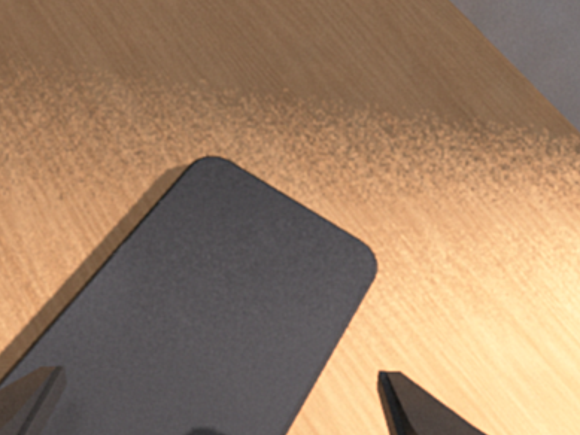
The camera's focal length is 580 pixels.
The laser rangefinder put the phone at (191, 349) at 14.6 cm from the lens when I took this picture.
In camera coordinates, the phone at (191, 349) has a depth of 14.6 cm.
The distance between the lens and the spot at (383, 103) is 21.2 cm.
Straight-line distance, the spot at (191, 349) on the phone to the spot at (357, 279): 5.1 cm.
